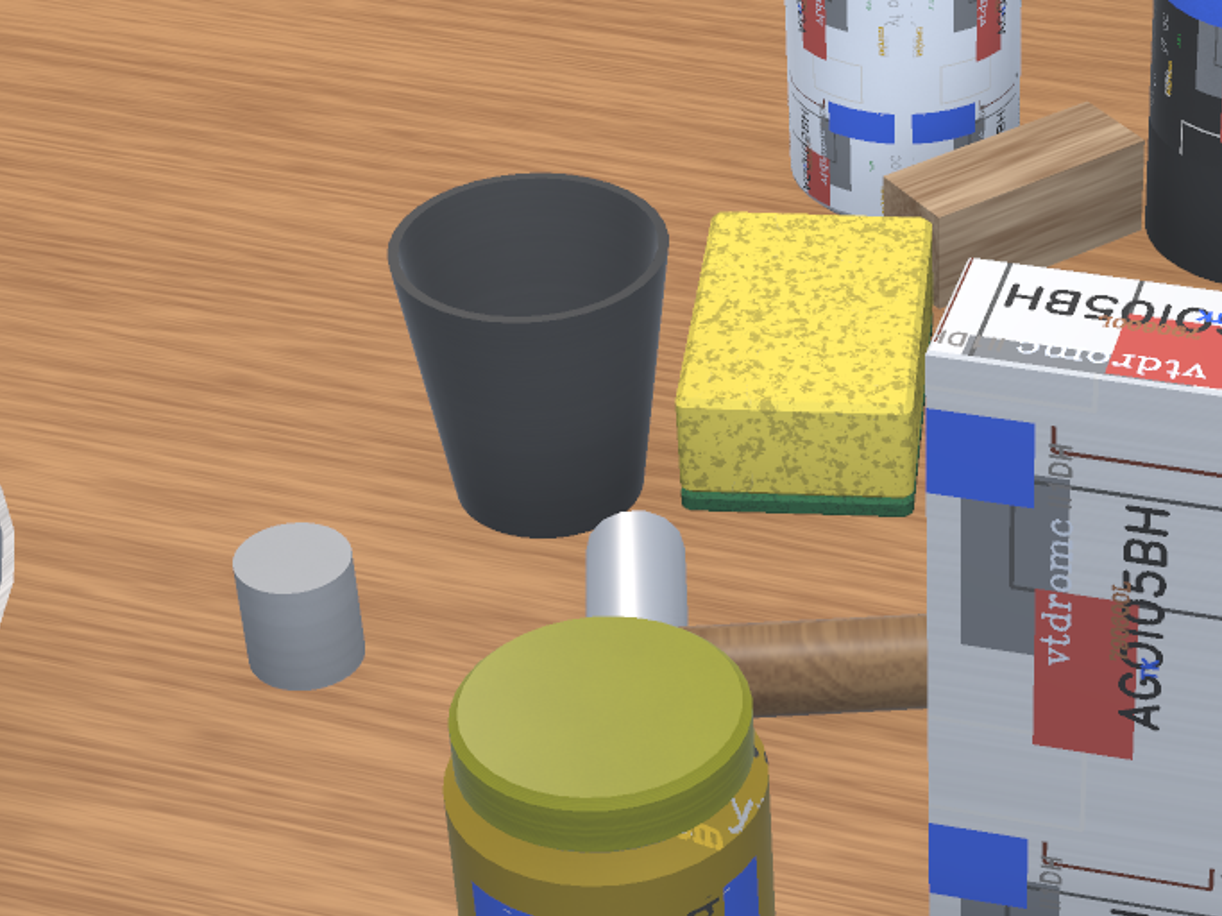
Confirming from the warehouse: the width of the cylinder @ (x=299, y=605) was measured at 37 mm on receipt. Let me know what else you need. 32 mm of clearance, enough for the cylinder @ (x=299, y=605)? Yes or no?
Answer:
no
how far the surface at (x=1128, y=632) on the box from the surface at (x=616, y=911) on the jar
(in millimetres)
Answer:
161 mm
